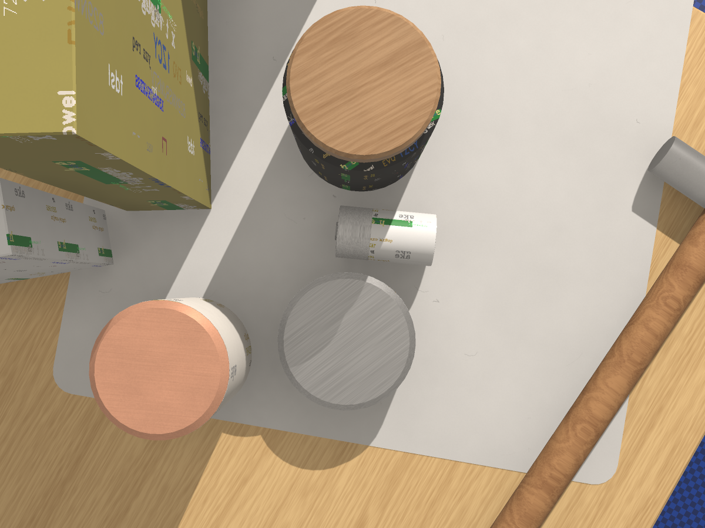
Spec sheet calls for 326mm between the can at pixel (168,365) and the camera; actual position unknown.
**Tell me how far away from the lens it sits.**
448mm.

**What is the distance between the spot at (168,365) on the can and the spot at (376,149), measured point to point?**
156mm.

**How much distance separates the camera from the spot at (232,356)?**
466mm.

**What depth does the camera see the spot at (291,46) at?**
563mm.

